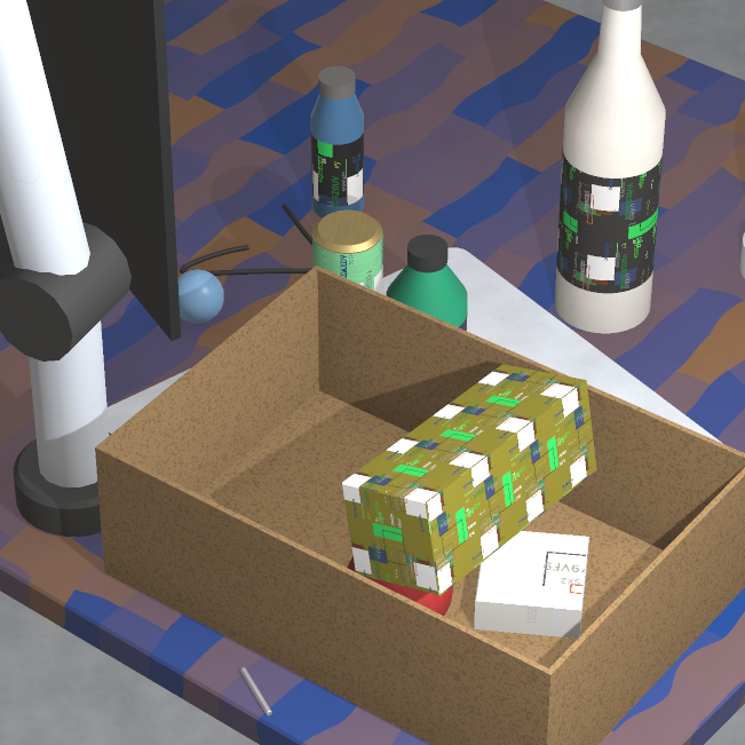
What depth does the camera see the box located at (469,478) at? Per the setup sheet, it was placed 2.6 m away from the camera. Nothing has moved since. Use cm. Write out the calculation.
Distance from the camera ≈ 260.0 cm (your figure)
So the depth is 260.0 cm.
